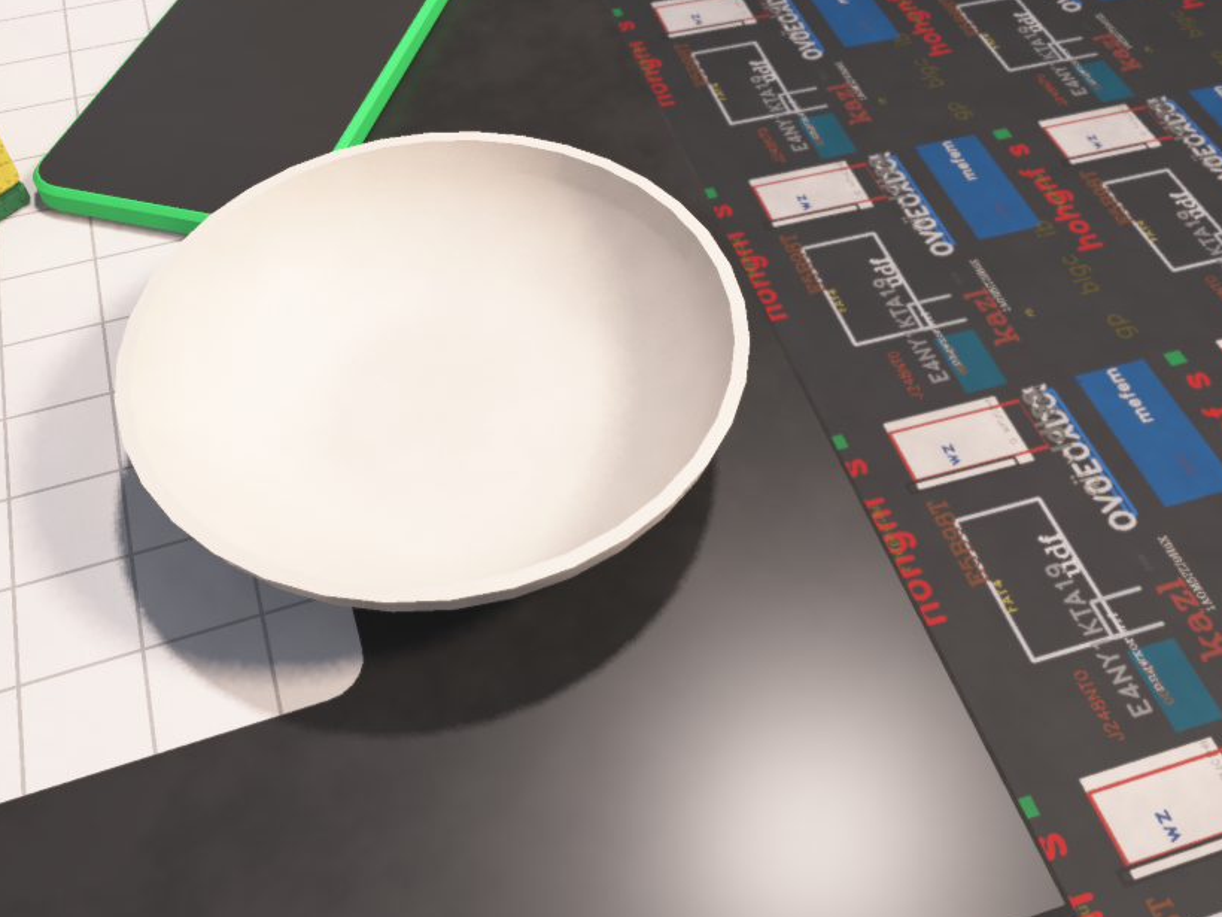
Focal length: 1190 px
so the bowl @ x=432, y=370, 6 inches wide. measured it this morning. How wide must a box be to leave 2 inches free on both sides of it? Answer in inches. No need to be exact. That comes to 10 inches.
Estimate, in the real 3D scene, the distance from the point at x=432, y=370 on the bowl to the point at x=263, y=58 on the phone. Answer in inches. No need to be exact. Straight line: 6 inches.
